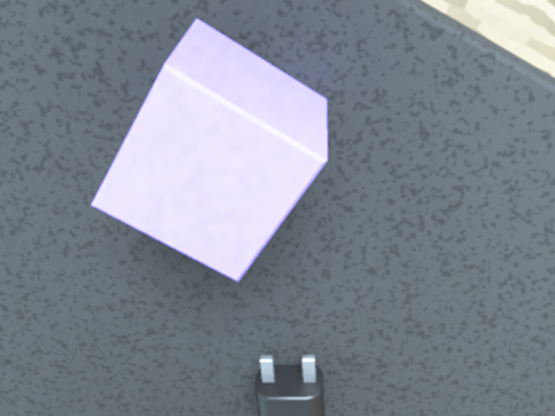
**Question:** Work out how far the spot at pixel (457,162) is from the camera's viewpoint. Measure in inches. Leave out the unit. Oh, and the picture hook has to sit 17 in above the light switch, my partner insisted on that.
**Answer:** 10.8

